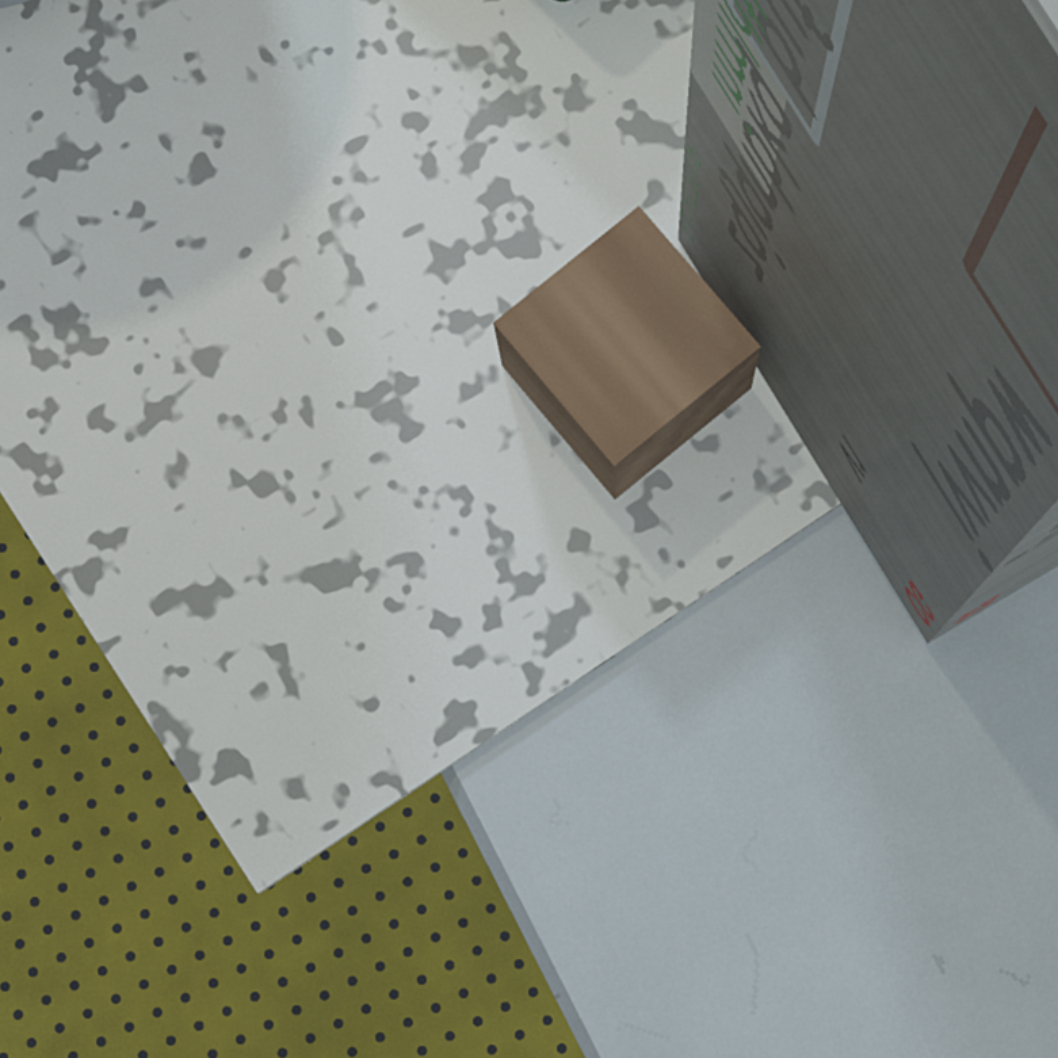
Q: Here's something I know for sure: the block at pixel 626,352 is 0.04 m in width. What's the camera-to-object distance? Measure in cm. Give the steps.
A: Physical size = 4.0 cm (as stated)
Edges: (547, 418), (706, 285)
Apparent size = sqrt((706 - 547)^2 + (418 - 285)^2) = 207 px
Focal length: about 2640 px
Depth = focal length * physical size / apparent size = 2640 * 4.0 / 207 = 51.0 cm
